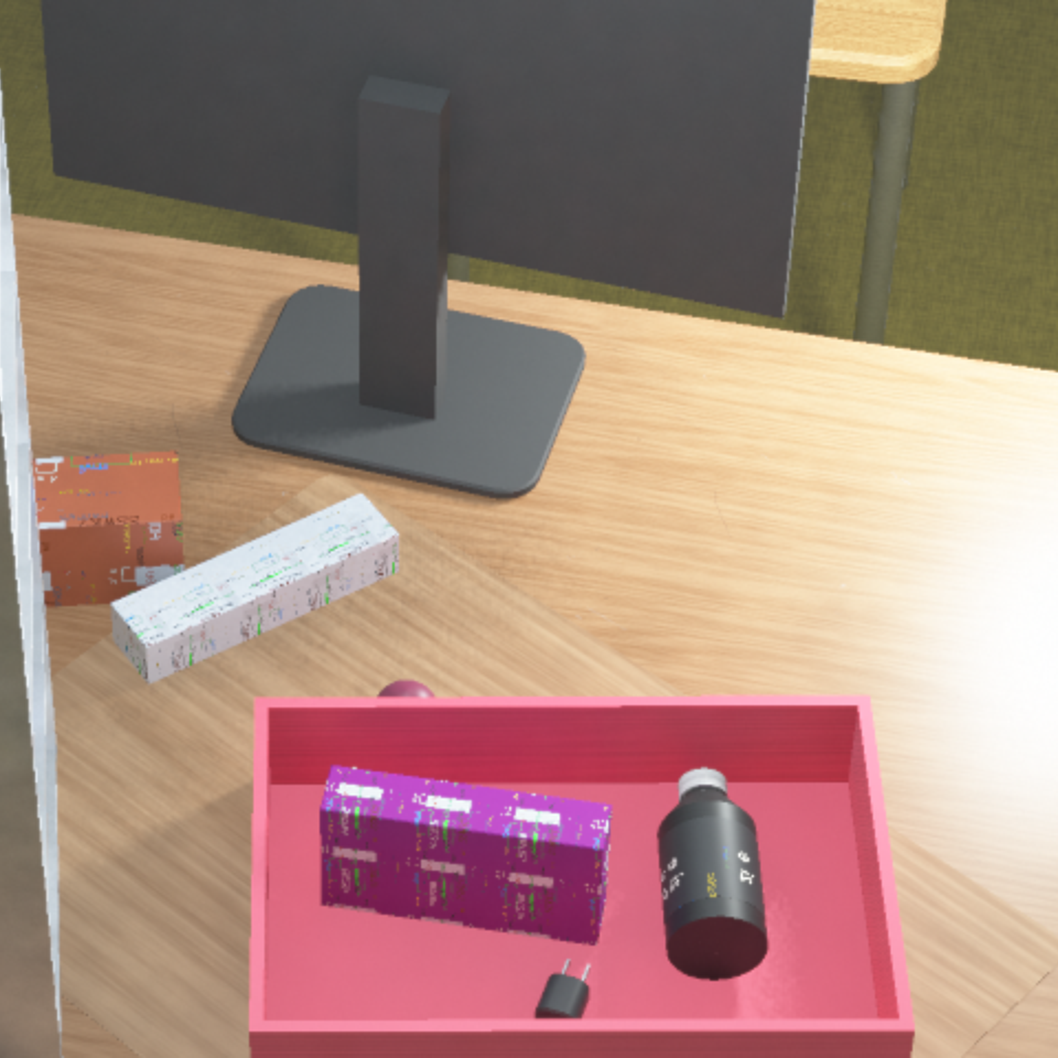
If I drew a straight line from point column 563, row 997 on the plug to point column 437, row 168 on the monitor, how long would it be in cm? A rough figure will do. 56
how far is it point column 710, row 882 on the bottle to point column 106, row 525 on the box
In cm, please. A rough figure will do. 47
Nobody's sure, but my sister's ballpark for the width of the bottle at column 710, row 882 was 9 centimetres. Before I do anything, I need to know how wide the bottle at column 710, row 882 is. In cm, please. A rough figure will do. 6
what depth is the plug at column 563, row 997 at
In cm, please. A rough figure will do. 230
